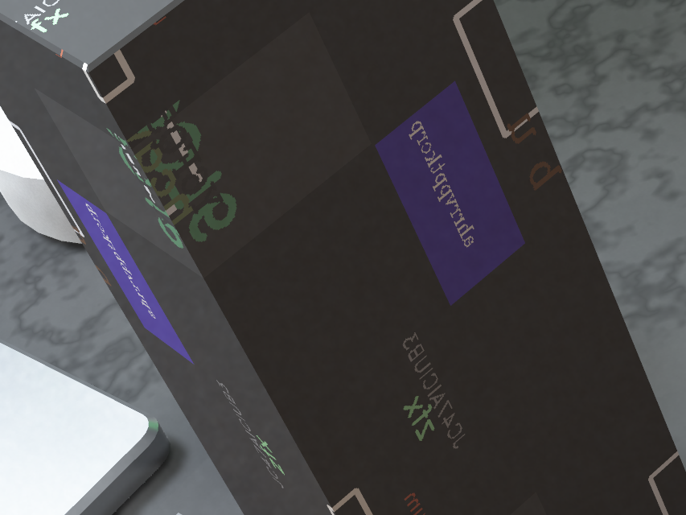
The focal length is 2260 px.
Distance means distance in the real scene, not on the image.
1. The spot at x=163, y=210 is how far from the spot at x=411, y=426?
8 cm.
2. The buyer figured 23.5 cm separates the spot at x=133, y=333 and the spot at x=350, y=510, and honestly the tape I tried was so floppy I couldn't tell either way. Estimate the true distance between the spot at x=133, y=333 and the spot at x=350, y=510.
22.7 cm.
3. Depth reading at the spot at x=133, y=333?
66.5 cm.
